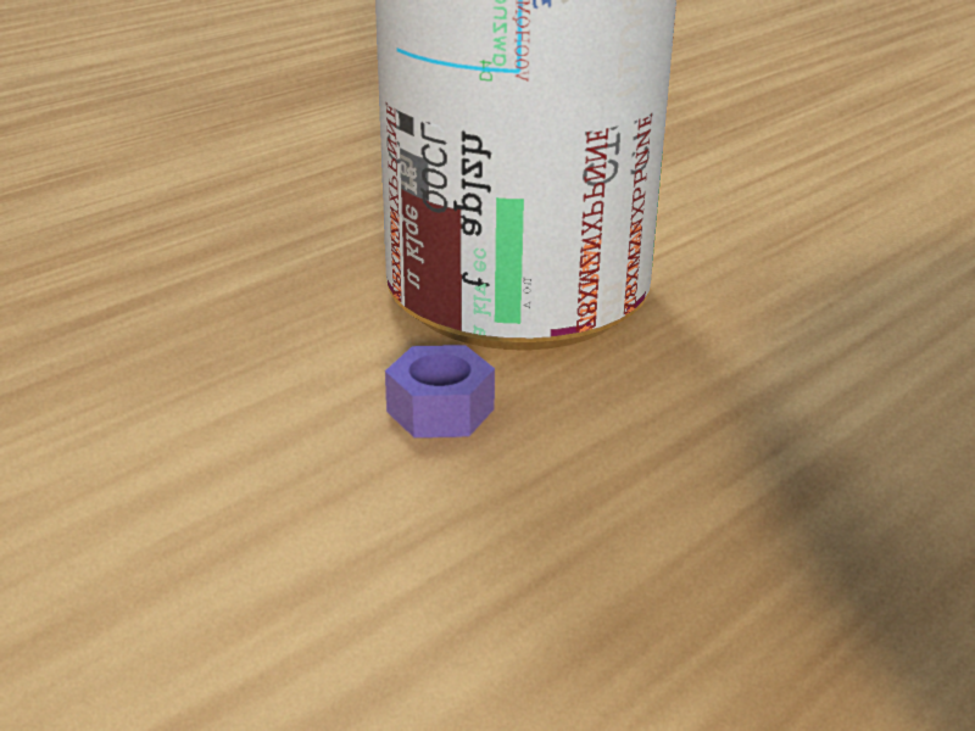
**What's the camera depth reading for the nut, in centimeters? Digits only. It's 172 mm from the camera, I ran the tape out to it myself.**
17.2

